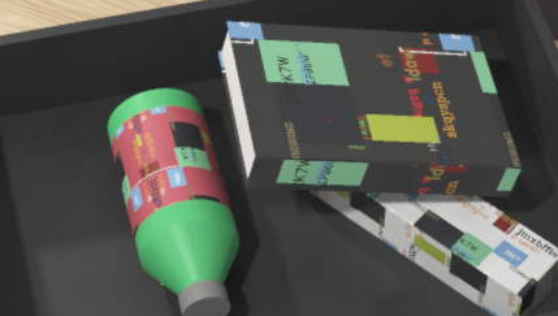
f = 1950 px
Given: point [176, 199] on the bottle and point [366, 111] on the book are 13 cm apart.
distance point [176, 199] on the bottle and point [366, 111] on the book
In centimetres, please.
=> 13
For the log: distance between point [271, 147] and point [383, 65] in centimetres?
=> 12
